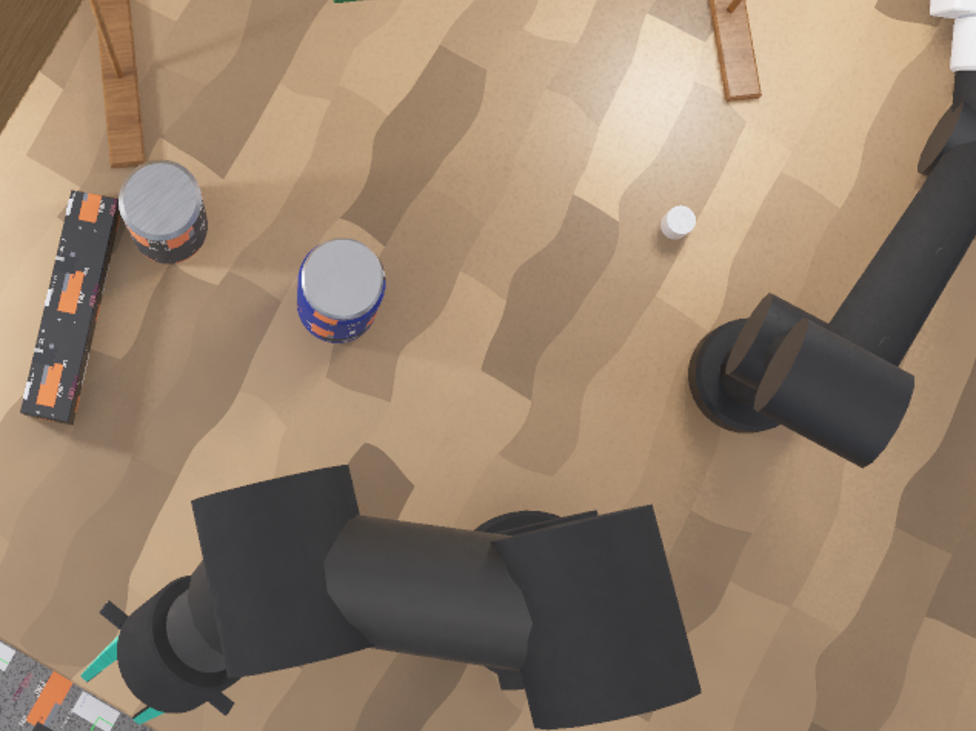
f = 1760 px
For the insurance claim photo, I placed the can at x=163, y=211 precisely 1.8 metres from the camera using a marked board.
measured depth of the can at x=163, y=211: 1.8 metres.
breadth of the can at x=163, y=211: 0.08 metres.
